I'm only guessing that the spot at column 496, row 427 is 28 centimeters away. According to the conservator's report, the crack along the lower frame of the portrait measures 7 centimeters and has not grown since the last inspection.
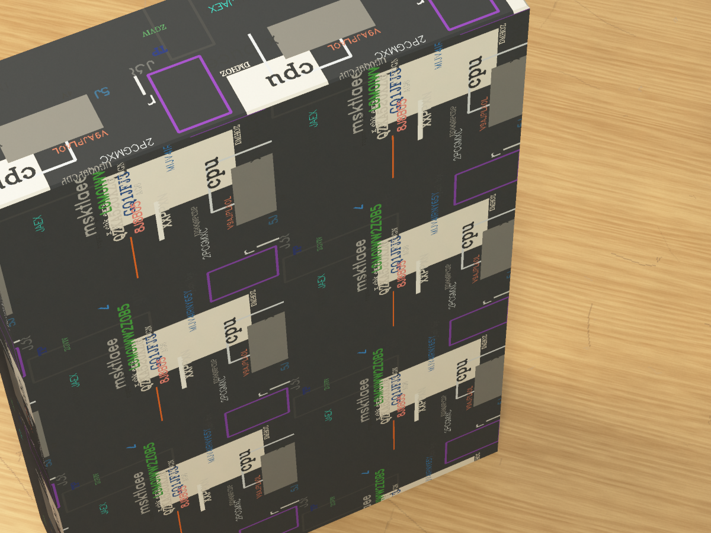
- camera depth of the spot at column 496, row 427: 98 centimeters.
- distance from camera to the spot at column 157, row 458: 87 centimeters.
